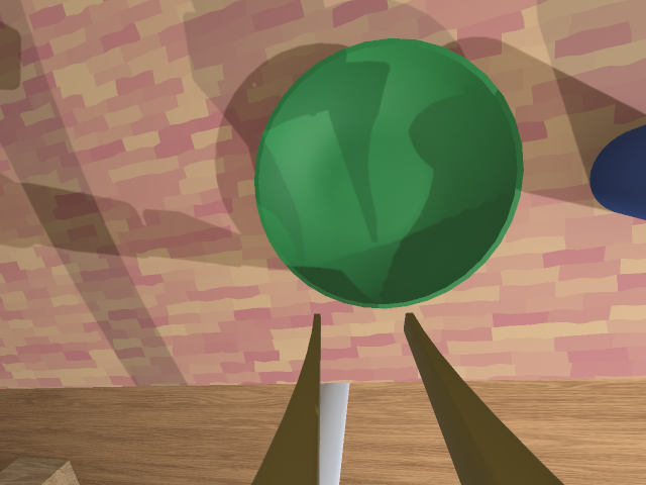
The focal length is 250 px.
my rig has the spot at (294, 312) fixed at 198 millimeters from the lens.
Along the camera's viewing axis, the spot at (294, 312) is 198 millimeters out.
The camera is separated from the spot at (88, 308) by 237 millimeters.
